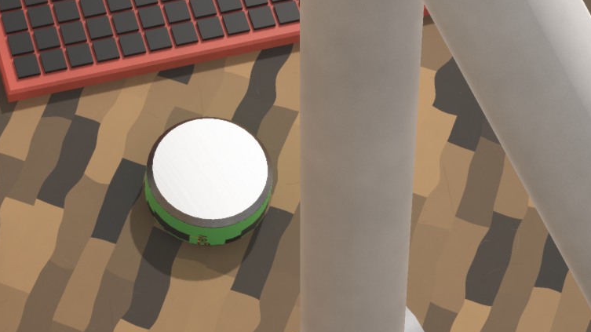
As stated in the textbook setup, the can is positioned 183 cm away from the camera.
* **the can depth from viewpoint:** 183 cm
